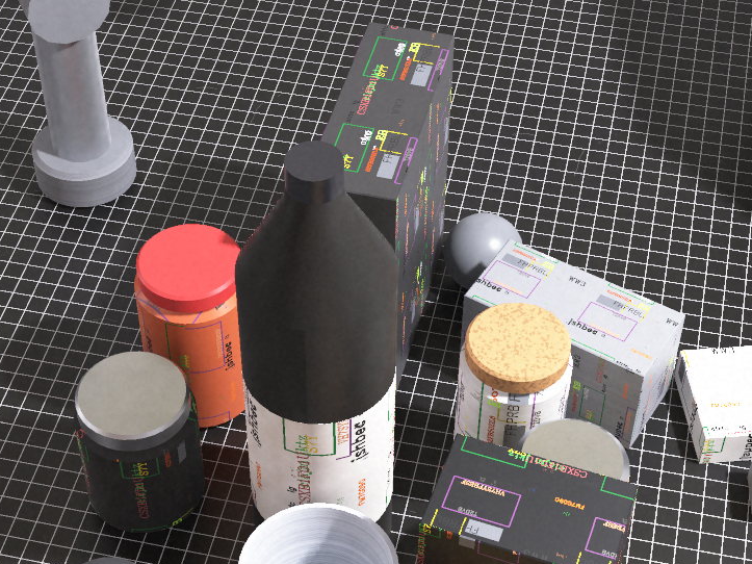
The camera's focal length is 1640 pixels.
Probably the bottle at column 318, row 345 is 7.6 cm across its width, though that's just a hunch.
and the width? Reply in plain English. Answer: Looks like 8.5 cm.
